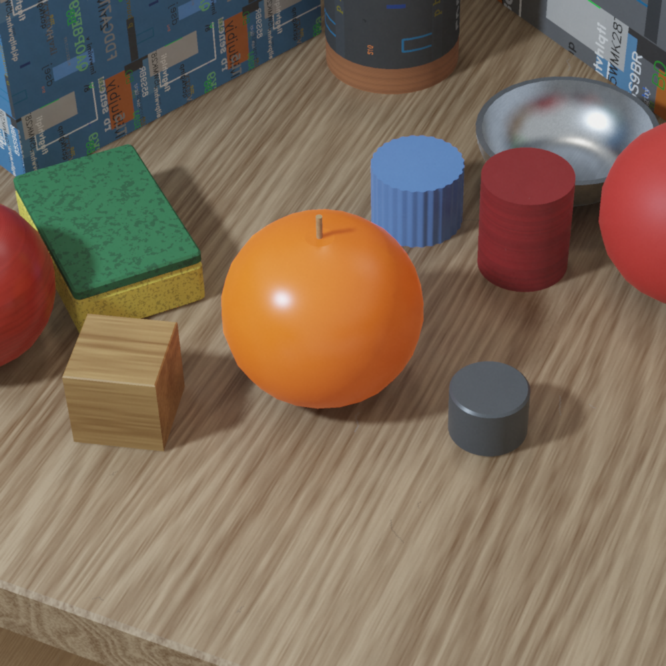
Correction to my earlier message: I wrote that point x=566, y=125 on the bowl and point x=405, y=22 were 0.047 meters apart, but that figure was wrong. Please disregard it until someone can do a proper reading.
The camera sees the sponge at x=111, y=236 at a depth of 0.735 meters.
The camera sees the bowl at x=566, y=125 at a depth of 0.818 meters.
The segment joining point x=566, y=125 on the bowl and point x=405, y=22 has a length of 0.092 meters.
